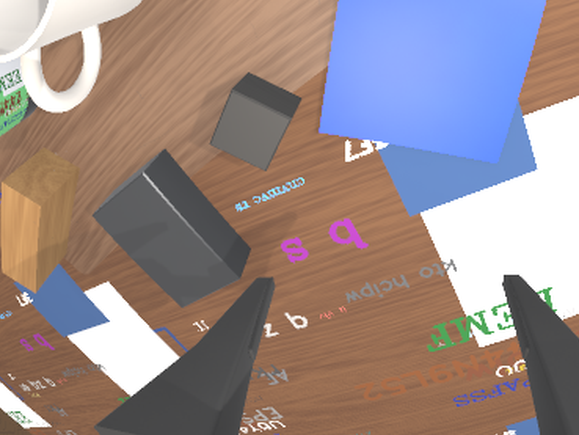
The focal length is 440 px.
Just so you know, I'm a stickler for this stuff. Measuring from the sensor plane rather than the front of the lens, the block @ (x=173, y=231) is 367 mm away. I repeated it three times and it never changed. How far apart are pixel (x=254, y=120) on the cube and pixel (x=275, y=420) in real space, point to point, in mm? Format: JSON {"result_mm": 463}
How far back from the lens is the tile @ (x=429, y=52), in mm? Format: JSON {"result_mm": 289}
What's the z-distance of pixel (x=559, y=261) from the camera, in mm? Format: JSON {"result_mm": 373}
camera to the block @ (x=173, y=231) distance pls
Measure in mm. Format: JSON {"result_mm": 367}
